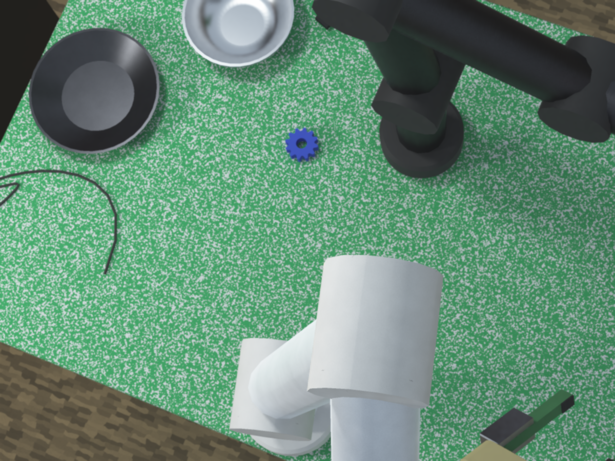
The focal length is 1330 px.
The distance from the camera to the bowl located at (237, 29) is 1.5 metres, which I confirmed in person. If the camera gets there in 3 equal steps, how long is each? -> 0.5 metres
